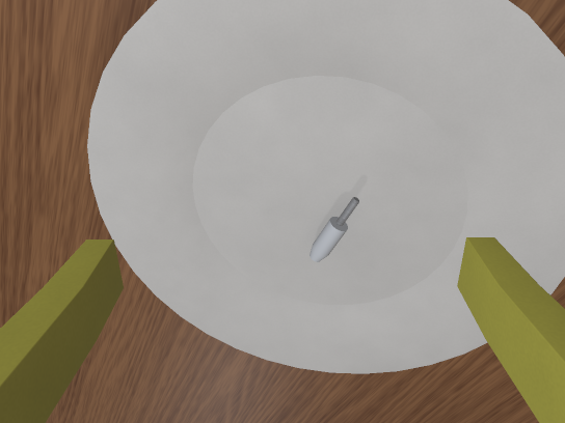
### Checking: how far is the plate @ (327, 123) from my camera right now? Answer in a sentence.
It's about 224mm away.

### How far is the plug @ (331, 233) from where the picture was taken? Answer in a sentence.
That's 247mm.

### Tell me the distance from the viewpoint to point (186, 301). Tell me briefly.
300mm or so.

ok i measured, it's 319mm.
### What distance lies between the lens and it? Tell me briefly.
319mm from the camera.

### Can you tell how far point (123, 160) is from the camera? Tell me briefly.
Depth: 262mm.

